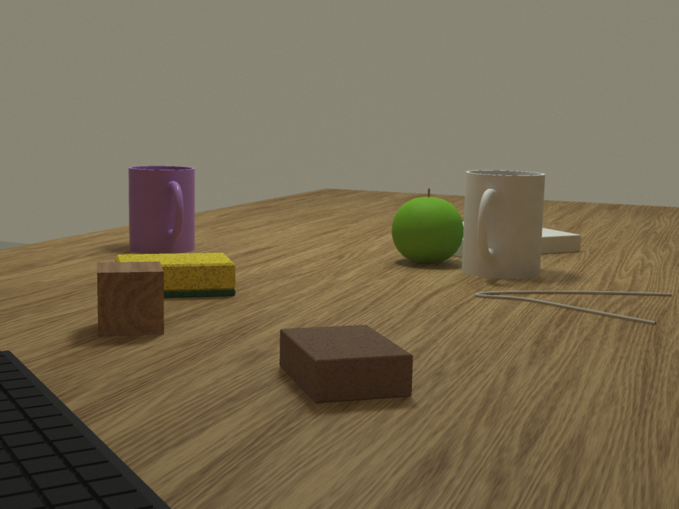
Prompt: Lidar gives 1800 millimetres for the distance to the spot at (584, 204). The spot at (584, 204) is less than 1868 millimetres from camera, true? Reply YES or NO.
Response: YES

